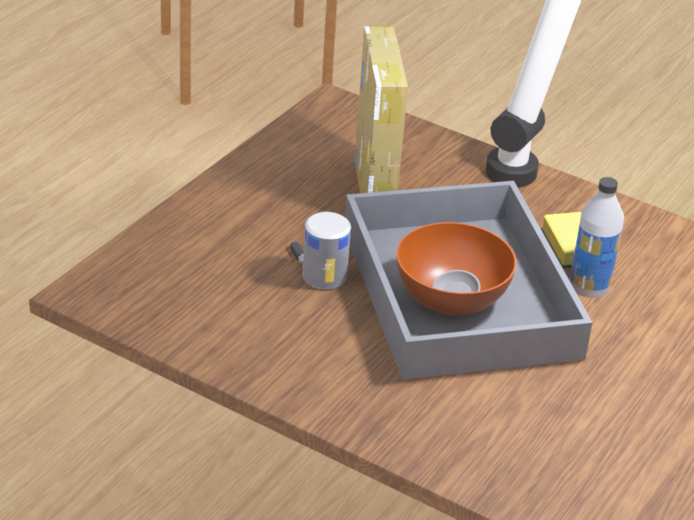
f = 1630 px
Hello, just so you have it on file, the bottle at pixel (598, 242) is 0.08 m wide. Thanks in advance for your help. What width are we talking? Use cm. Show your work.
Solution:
Actual size = 8.0 cm (as stated)
No estimate is needed, so the answer is 8.0 cm.
